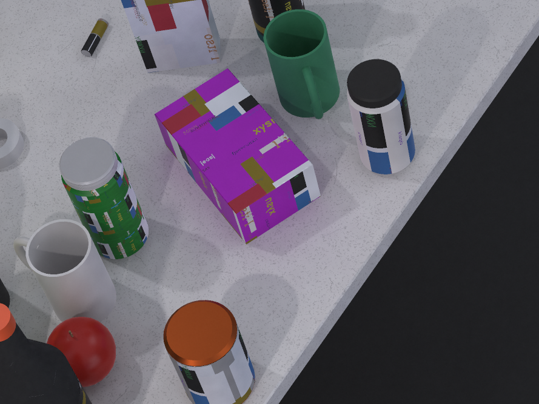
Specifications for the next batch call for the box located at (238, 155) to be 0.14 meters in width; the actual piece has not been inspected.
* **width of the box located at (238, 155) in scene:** 0.11 meters
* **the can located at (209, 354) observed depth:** 1.62 meters
